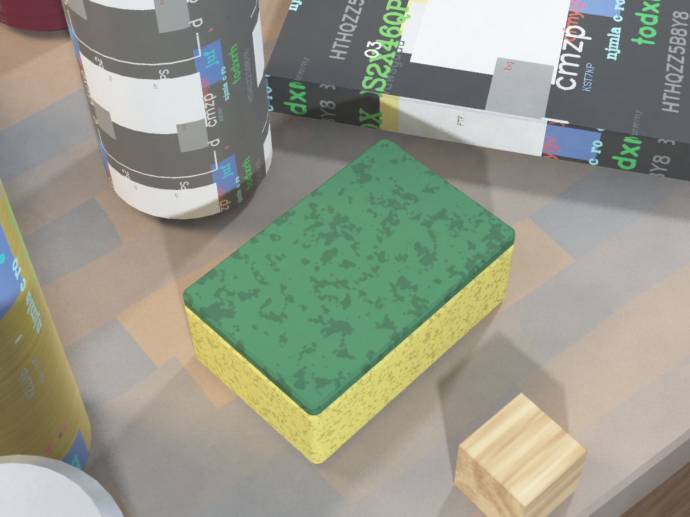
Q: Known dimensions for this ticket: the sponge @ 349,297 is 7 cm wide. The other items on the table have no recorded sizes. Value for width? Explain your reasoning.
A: Actual span ~ 7.0 cm (given)
Answer: 7.0 cm
